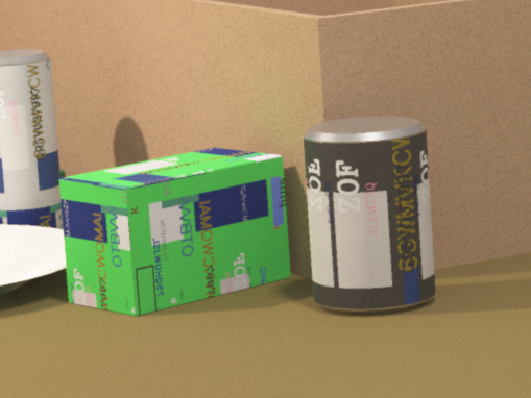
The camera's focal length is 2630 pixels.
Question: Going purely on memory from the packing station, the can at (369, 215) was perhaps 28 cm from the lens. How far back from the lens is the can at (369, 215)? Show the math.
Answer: Actual size ~ 12.3 cm
Endpoints: (363, 116), (375, 315)
Apparent size = sqrt((375 - 363)**2 + (315 - 116)**2) = 199 px
Depth = focal length * actual size / apparent size = 2630 * 12.3 / 199 = 162.6 cm
